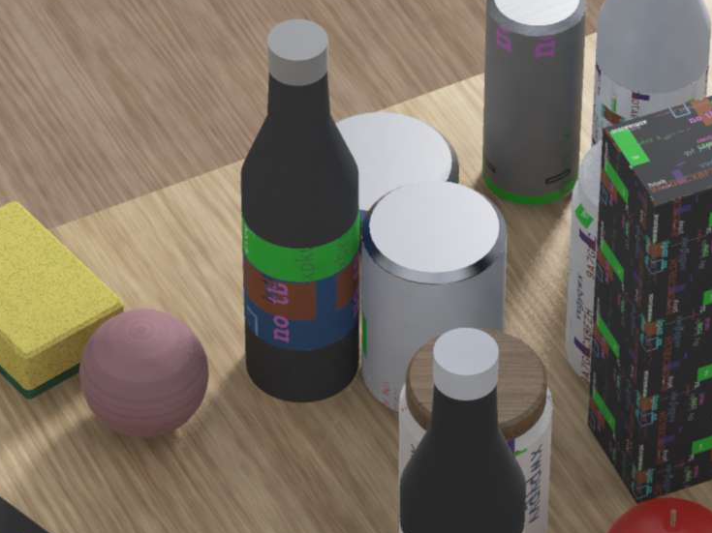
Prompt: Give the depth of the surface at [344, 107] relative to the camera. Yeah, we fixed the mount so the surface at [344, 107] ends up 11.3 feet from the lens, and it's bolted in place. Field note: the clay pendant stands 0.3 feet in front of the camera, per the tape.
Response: 11.3 feet

